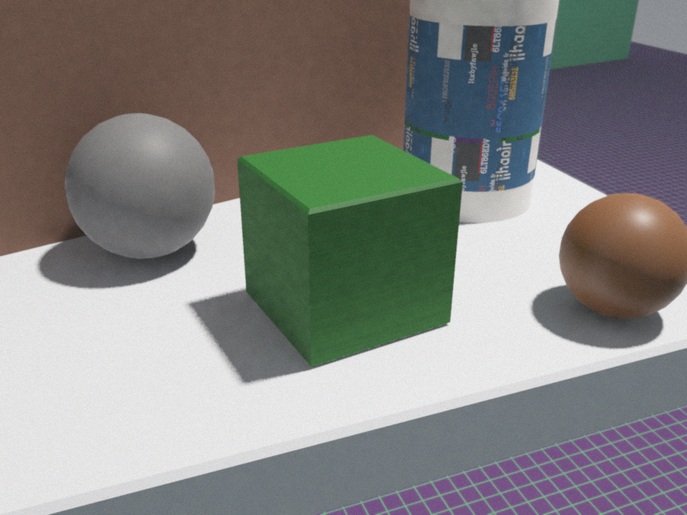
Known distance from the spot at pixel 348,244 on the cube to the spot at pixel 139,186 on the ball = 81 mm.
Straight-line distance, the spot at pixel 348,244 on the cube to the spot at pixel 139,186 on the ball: 81 mm.
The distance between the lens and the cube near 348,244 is 182 mm.
